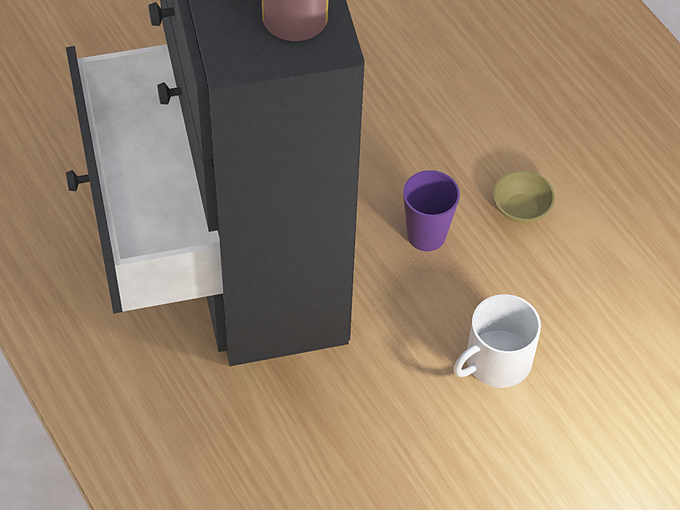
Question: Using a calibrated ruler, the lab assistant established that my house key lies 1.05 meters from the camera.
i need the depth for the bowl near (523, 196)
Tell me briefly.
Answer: It's about 2.41 meters away.

